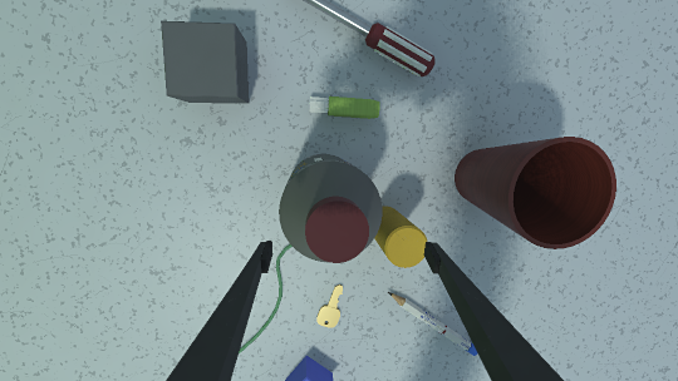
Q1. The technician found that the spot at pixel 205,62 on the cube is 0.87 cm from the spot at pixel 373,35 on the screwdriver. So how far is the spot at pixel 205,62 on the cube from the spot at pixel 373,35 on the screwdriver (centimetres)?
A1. Roughly 12.4 cm. The 0.87 cm figure must have the wrong number or unit.

